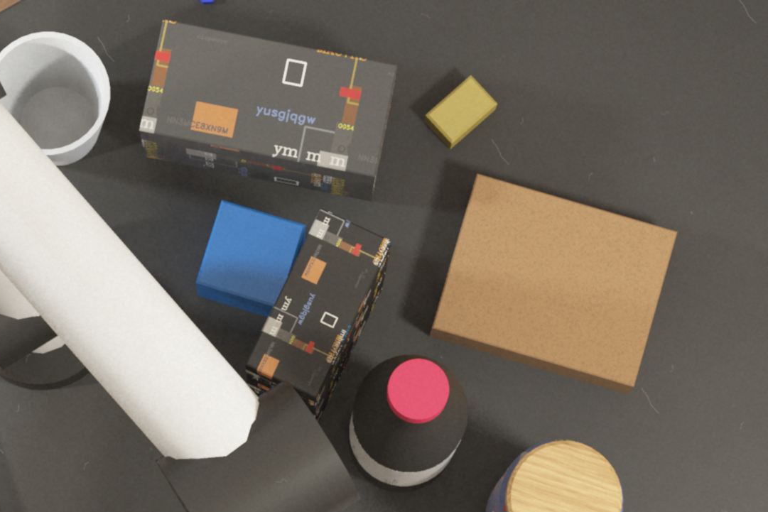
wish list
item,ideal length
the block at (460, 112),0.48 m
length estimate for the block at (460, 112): 0.04 m
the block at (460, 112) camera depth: 1.73 m
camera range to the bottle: 1.51 m
